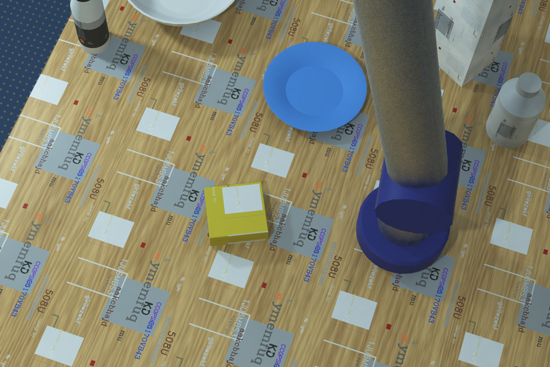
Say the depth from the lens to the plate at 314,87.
1.44 m

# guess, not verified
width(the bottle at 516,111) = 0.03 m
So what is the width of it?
0.06 m

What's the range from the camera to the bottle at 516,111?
1.34 m

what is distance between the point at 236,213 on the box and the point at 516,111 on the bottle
0.38 m

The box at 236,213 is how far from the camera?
1.33 m

